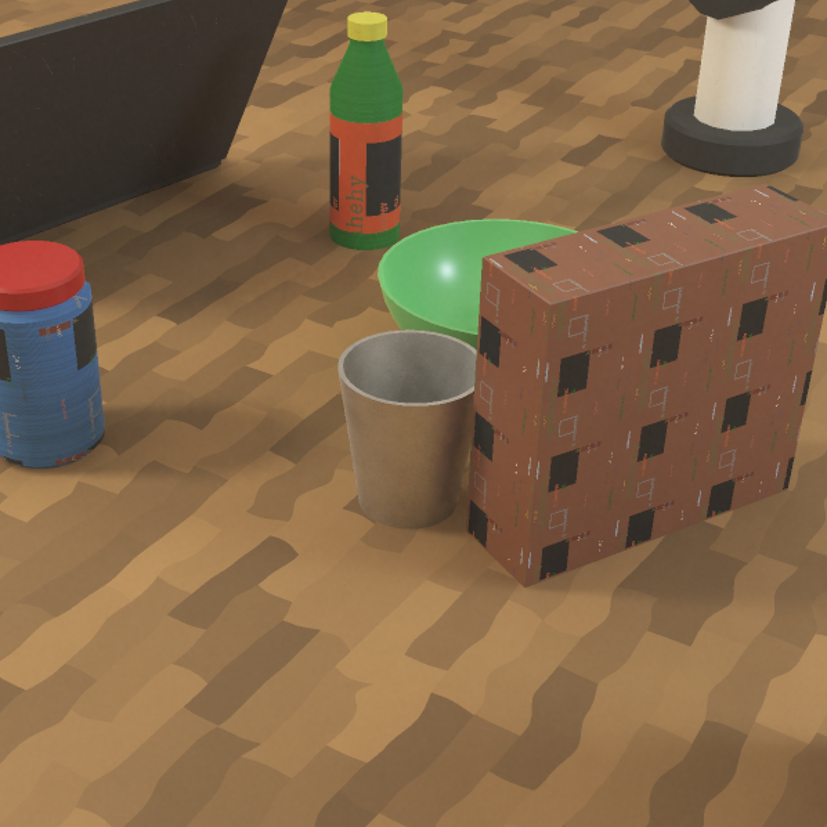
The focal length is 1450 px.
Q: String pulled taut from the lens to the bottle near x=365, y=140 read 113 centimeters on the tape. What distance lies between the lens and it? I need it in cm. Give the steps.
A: Distance = 113.0 cm (from the question)
There's nothing to calculate: the depth is 113.0 cm.
